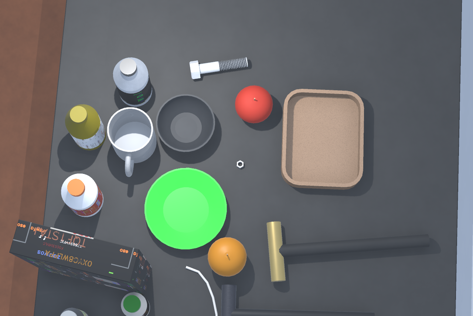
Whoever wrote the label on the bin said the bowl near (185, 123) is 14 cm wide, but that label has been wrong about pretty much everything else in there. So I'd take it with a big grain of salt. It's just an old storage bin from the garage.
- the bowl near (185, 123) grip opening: 11 cm.
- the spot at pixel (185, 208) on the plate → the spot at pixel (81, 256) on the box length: 36 cm.
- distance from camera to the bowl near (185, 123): 194 cm.
